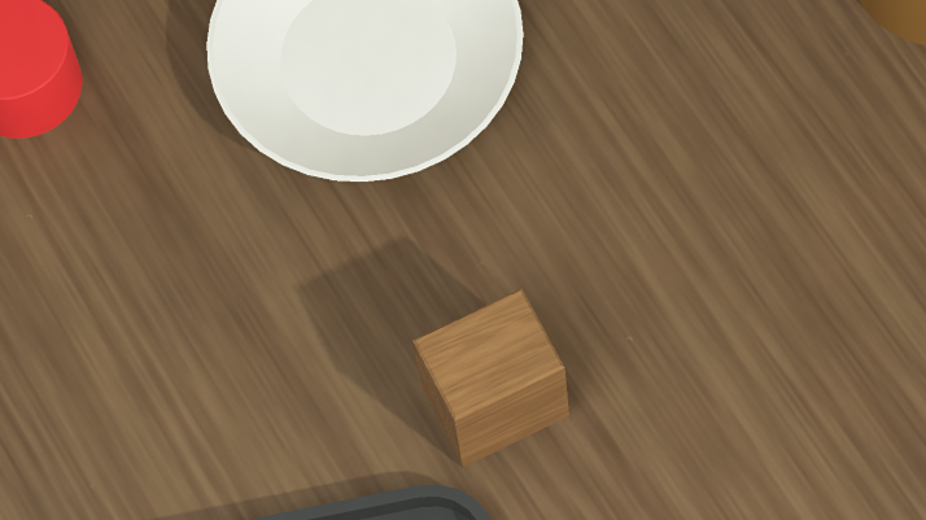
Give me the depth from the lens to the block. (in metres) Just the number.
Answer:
1.49
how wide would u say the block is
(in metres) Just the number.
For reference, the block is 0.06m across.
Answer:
0.06
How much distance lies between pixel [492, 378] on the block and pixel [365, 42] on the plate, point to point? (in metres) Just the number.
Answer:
0.21
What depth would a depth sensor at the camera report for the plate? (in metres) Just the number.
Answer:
1.54
